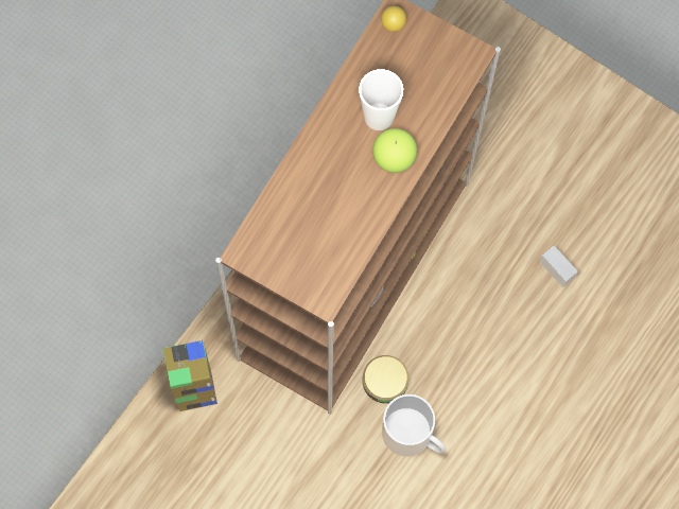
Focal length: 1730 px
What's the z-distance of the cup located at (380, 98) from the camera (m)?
The cup located at (380, 98) sits about 2.65 meters away.
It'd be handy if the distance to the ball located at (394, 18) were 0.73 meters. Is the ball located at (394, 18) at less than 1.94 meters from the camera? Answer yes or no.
No.
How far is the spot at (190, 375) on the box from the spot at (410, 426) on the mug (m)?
Roughly 0.44 meters in a straight line.
